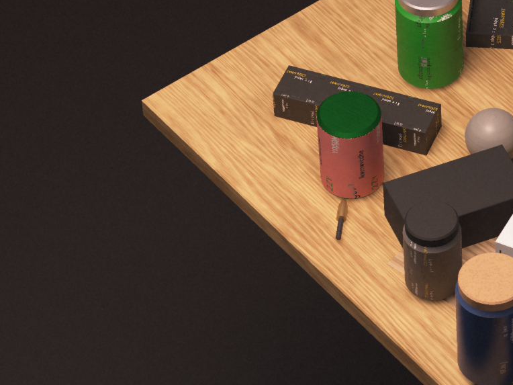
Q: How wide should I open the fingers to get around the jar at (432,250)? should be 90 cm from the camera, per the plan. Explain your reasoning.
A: Depth ≈ 353.3 cm
Edge pixels: (404, 251), (461, 249)
Size in the image = √((461 - 404)² + (251 - 249)²) = 57 px
Focal length ≈ 3200 px
Actual size = depth × size in the image / focal length = 353.3 × 57 / 3200 = 6.3 cm
